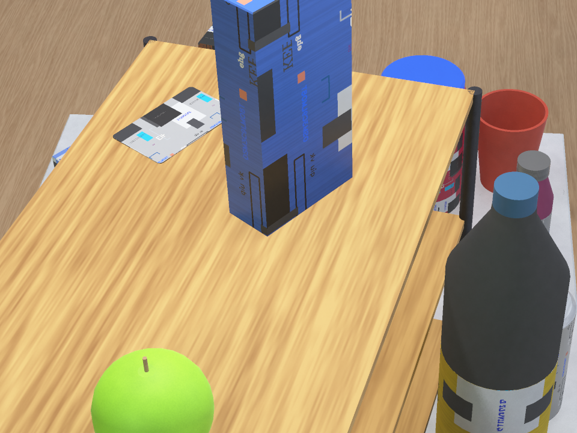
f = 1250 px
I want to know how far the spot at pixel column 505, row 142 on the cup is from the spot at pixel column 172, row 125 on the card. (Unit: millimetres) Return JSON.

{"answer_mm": 420}

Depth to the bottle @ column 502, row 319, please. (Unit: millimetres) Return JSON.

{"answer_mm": 858}

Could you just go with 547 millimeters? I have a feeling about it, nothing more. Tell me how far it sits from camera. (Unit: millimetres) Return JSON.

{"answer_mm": 858}

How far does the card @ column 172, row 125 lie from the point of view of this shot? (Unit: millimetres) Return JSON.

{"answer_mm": 967}

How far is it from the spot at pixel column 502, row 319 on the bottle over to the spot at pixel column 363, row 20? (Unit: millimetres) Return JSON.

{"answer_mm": 2151}

